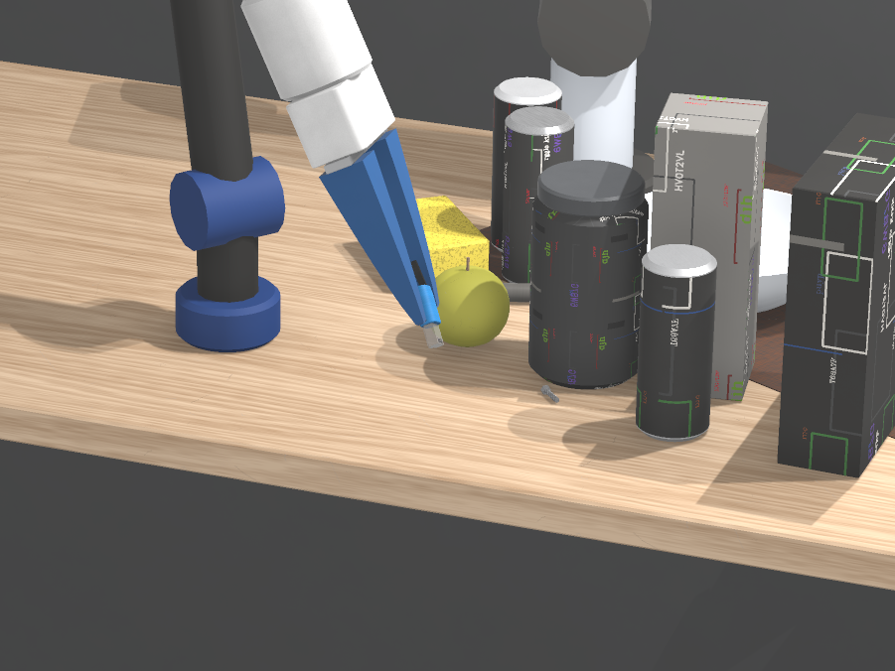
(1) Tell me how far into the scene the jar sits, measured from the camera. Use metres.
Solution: 2.81m
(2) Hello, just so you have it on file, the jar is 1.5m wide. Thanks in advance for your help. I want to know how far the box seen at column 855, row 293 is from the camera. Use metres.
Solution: 2.68m
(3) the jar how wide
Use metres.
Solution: Roughly 0.08m. The 1.5m figure must have the wrong number or unit.
